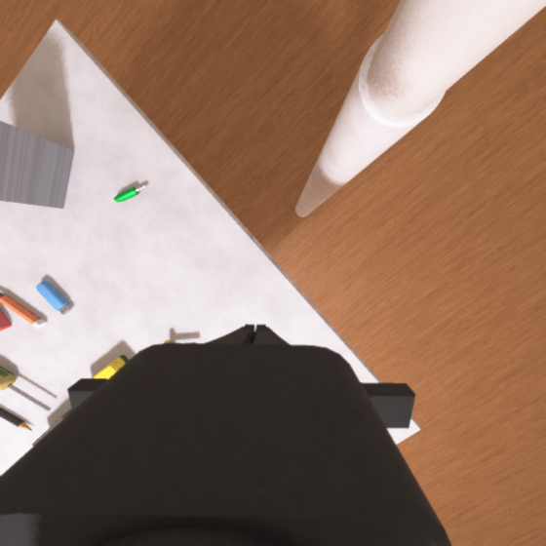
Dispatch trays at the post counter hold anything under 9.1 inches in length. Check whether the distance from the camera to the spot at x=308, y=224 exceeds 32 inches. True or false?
true
